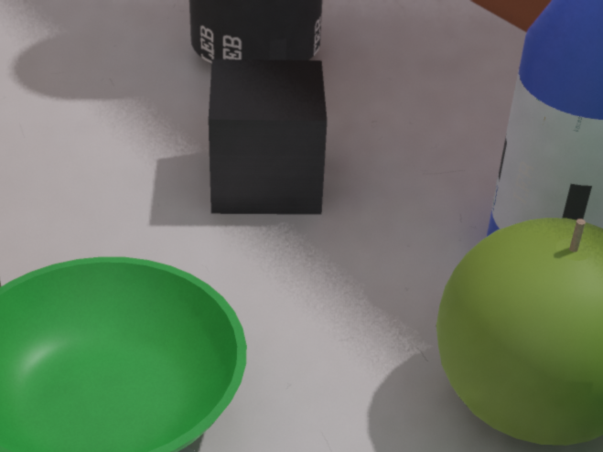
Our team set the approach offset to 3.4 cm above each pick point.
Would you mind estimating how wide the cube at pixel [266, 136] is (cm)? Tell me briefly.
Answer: Edge to edge, the cube at pixel [266, 136] spans 4.4 cm.
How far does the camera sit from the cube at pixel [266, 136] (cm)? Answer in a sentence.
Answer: Measured from the camera, the cube at pixel [266, 136] is 39.4 cm away.
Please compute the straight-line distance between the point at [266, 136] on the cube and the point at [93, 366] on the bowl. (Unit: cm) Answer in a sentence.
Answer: Going straight from the point at [266, 136] on the cube to the point at [93, 366] on the bowl covers 11 cm.
